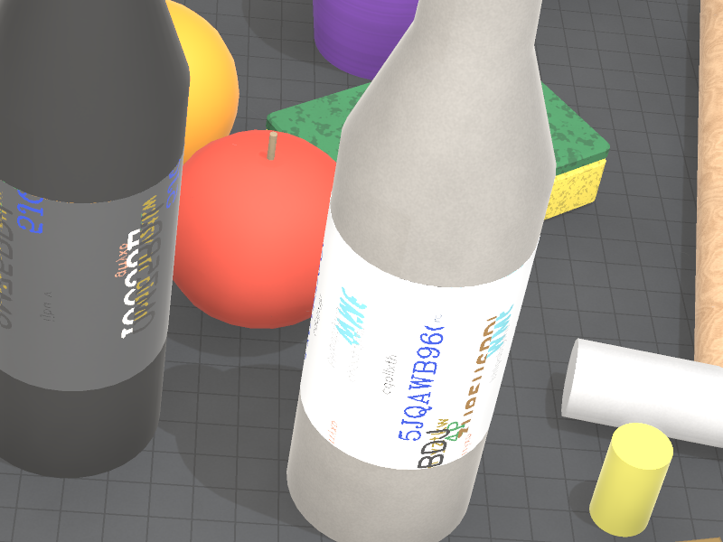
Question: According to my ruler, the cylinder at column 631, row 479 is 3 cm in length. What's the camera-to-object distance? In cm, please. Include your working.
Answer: Physical span = 3.0 cm (from the question)
Edges: (613, 534), (649, 426)
Apparent span = √((649 − 613)² + (534 − 426)²) = 114 px
Focal length ≈ 1900 px
Distance from the camera = focal length × physical span ÷ apparent span = 1900 × 3.0 ÷ 114 = 50.0 cm
